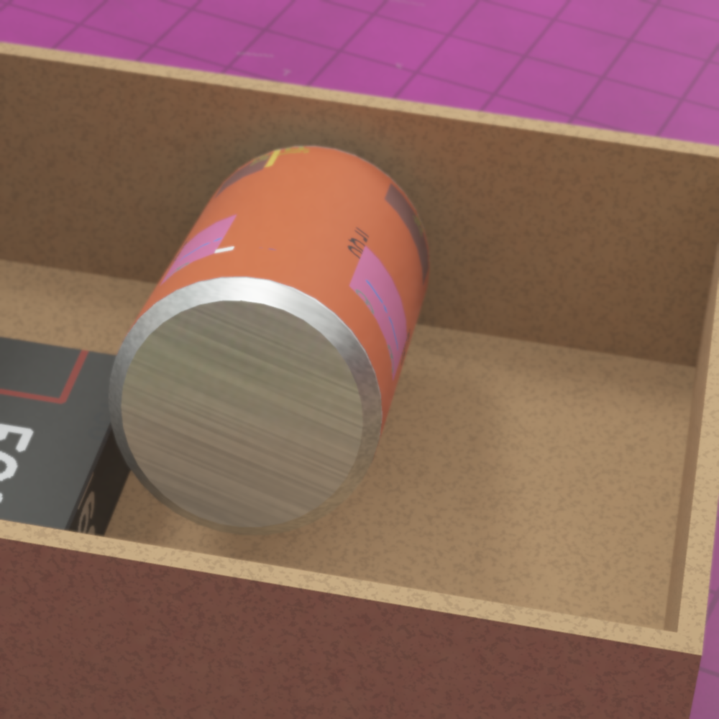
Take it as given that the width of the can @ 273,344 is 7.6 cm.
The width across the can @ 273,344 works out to 7.6 cm.
